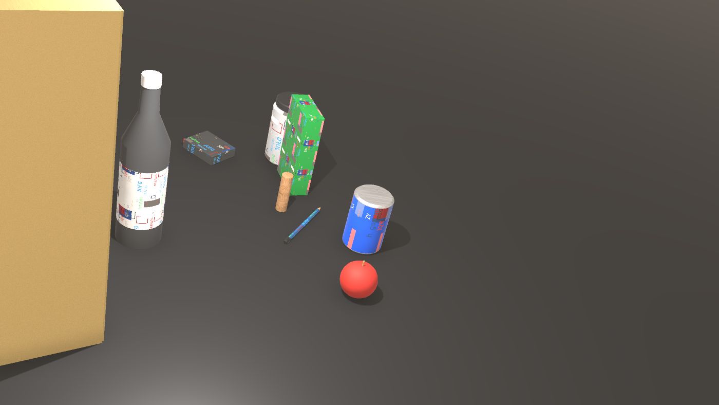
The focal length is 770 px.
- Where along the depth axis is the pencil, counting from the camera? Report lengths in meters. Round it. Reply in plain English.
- It's roughly 1.4 meters from the lens.
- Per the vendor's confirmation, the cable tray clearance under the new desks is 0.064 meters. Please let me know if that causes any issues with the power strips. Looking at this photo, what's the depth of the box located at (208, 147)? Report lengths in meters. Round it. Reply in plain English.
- I'd say 1.6 meters.
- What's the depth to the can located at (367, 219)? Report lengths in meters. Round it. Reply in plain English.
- I'd estimate 1.4 meters.
